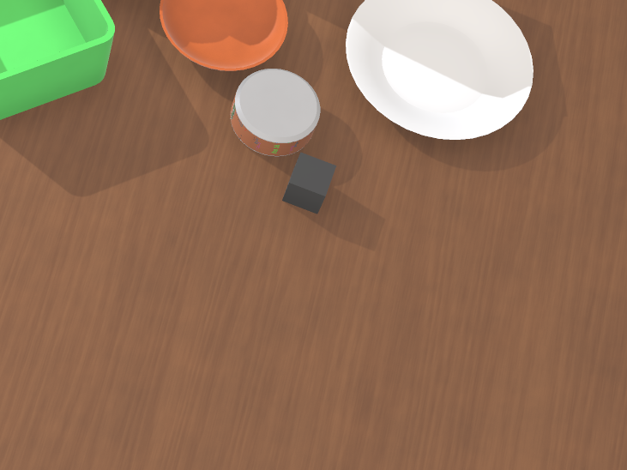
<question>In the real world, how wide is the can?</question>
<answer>about 0.08 m</answer>
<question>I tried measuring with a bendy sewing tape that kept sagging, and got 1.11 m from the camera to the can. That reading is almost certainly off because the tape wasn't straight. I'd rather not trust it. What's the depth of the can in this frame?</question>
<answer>about 1.88 m</answer>
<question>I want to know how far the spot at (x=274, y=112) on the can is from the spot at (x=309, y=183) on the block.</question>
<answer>about 0.08 m</answer>
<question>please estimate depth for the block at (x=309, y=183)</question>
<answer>about 1.84 m</answer>
